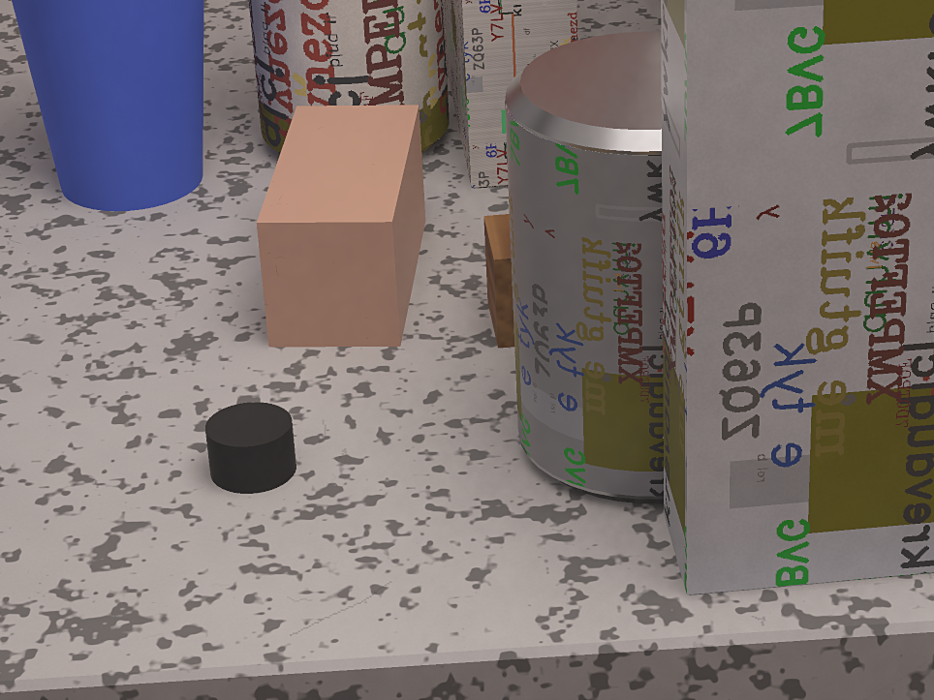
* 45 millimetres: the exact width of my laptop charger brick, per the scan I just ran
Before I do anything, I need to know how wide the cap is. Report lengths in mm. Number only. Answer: 23
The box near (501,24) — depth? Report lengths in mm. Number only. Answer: 773
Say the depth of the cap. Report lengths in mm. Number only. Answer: 625
